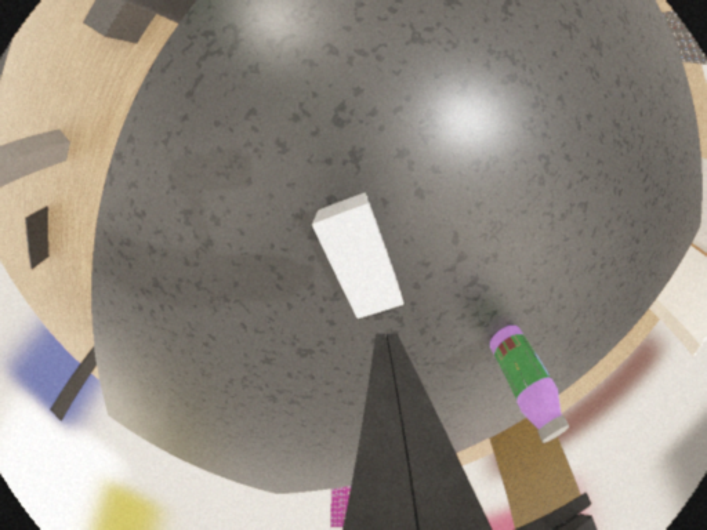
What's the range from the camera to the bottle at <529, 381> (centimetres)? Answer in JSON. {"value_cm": 19.3}
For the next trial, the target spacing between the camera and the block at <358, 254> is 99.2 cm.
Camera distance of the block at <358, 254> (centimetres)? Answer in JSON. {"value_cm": 17.6}
